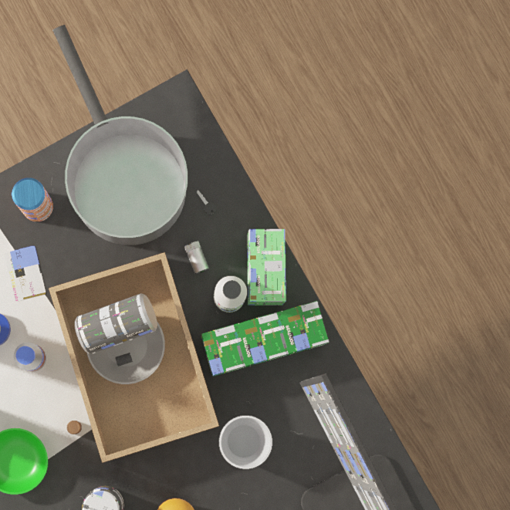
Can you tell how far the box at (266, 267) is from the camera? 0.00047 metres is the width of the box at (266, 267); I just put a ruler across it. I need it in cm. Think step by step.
0.00047 metres can't be right, so I'll go by the picture.
Actual size ≈ 6.1 cm
Edges: (248, 267), (285, 267)
Apparent size = 285 - 248 = 37 px
Focal length ≈ 1310 px
Distance from the camera = focal length · actual size / apparent size = 1310 · 6.1 / 37 = 216.0 cm
